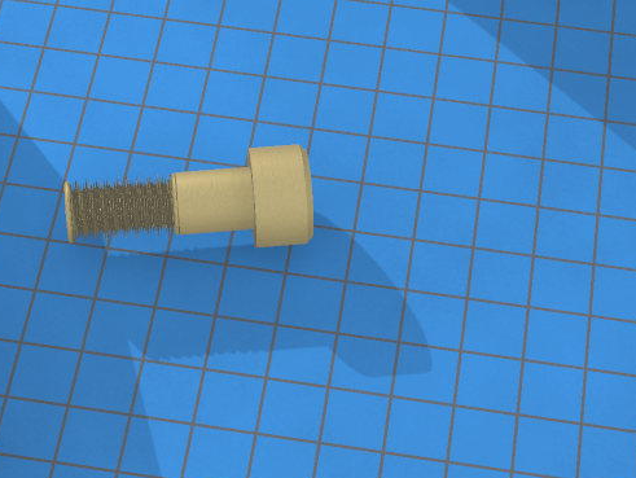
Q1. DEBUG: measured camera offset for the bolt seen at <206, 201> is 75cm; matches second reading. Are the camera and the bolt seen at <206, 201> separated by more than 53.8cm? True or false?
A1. true

